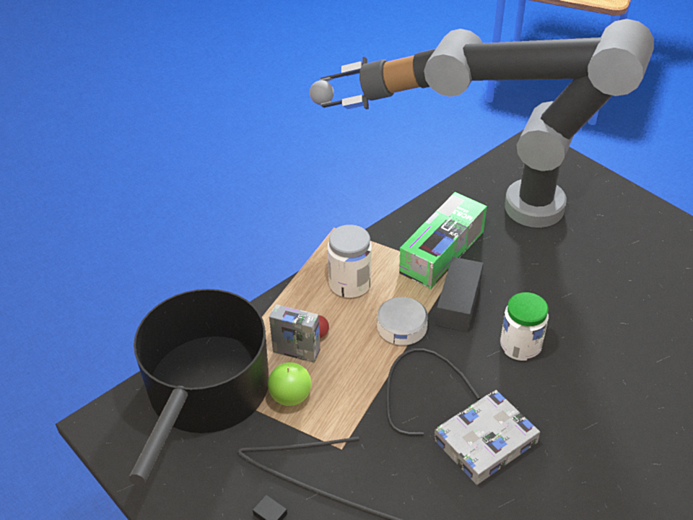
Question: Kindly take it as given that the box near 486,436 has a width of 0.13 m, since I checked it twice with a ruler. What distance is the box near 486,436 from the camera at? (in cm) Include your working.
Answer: True size = 13.0 cm (as stated)
Edge pixels: (453, 458), (519, 412)
Size in the image = √((519 − 453)² + (458 − 412)²) = 80 px
Focal length ≈ 890 px
Depth = focal length × true size ÷ size in the image = 890 × 13.0 ÷ 80 = 144.6 cm
